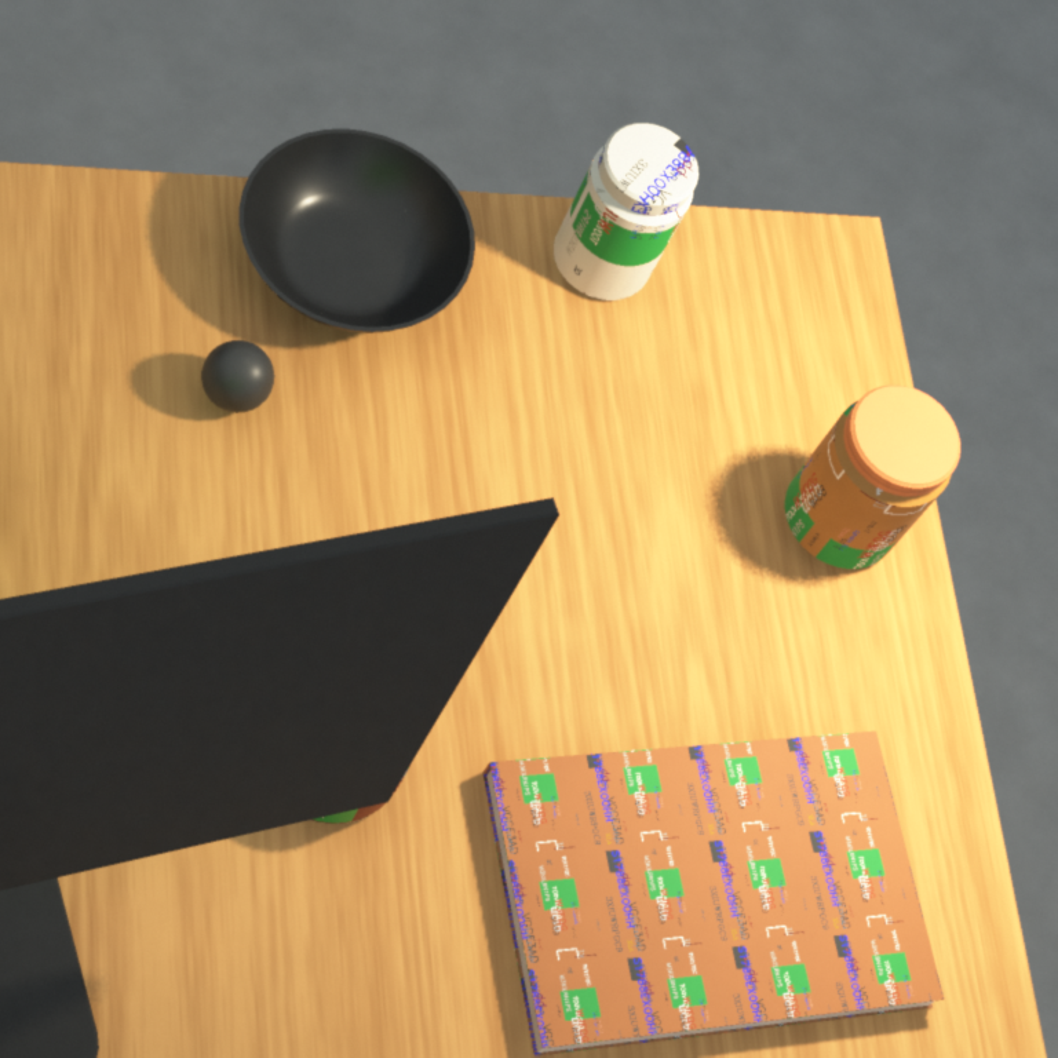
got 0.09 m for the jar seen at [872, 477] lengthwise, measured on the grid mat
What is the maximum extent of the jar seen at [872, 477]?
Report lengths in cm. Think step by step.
Physical size ≈ 9.0 cm (as stated)
So the length is 9.0 cm.
